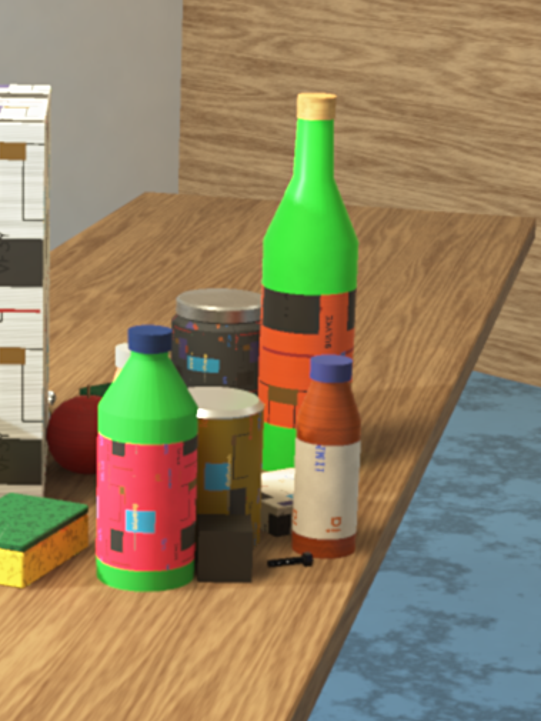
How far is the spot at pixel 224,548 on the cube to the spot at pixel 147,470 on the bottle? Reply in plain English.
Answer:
The direct distance between the spot at pixel 224,548 on the cube and the spot at pixel 147,470 on the bottle works out to 0.08 m.
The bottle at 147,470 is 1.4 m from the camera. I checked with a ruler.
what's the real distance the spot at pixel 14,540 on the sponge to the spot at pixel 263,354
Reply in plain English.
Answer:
The vector from the spot at pixel 14,540 on the sponge to the spot at pixel 263,354 has a length of 0.34 m.
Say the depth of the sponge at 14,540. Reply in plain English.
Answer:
The camera is separated from the sponge at 14,540 by 1.42 m.
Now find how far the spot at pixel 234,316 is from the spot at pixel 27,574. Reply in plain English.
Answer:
Measured in 3D, the distance from the spot at pixel 27,574 to the spot at pixel 234,316 is 0.42 m.
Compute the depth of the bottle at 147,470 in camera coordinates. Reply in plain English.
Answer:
The camera depth at the bottle at 147,470 is 1.4 m.
